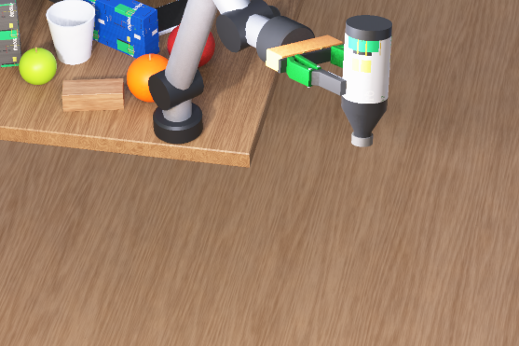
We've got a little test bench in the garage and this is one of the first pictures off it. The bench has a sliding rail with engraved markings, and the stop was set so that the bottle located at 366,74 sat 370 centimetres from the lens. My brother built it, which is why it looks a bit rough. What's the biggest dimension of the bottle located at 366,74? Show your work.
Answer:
Distance = 370.0 cm (given)
Edge pixels: (361, 146), (369, 15)
Apparent size = √((369 - 361)² + (146 - 15)²) = 131 px
Focal length ≈ 2290 px
Actual size = distance × apparent size / focal length = 370.0 × 131 / 2290 = 21.2 cm
